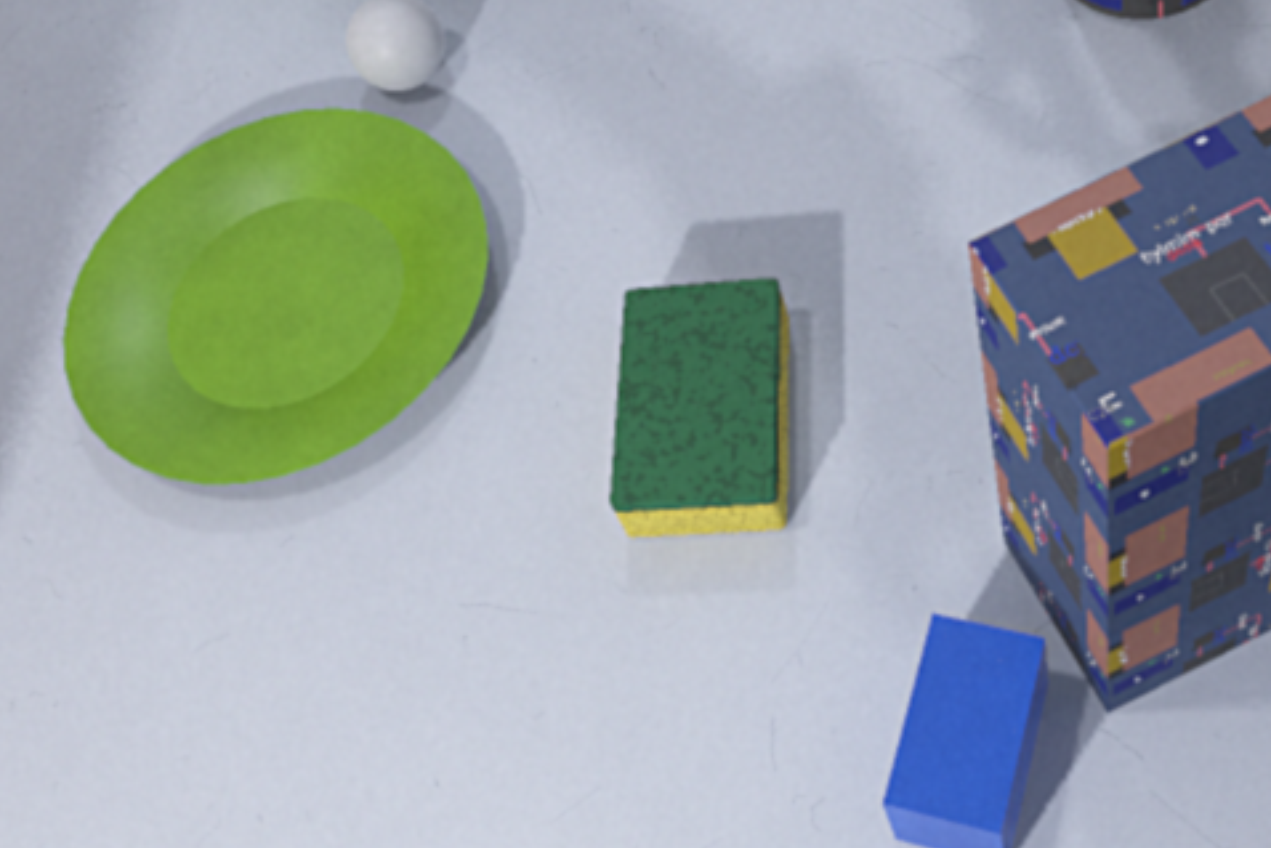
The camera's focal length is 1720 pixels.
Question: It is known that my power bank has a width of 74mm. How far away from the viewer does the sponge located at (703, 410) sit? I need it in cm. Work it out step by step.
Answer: Actual size: about 5.8 cm
Edges: (618, 406), (788, 406)
Apparent size = 788 - 618 = 170 px
Distance from the camera = focal length * actual size / apparent size = 1720 * 5.8 / 170 = 58.7 cm
